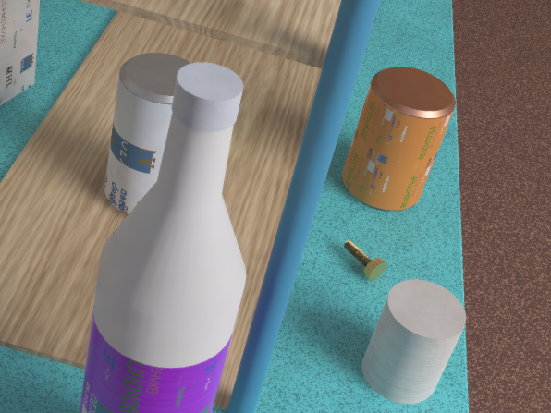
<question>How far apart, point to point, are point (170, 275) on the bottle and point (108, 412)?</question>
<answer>The 3D distance between point (170, 275) on the bottle and point (108, 412) comes to 108 millimetres.</answer>
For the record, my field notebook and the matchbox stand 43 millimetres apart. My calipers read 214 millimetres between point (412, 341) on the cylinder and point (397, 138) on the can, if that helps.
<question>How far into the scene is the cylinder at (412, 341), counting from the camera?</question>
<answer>The camera sees the cylinder at (412, 341) at a depth of 693 millimetres.</answer>
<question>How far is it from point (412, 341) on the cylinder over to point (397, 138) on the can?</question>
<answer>The Euclidean distance from point (412, 341) on the cylinder to point (397, 138) on the can measures 214 millimetres.</answer>
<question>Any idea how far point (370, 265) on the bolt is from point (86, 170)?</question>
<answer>Measured point to point, point (370, 265) on the bolt and point (86, 170) are 250 millimetres apart.</answer>
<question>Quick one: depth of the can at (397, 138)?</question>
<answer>Seen from the camera, the can at (397, 138) lies at a depth of 845 millimetres.</answer>
